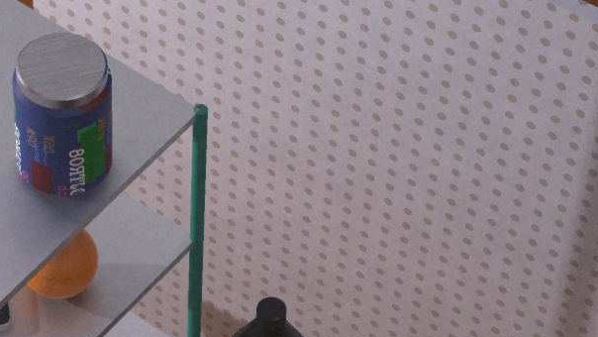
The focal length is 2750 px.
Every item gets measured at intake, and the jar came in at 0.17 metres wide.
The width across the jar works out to 0.17 metres.
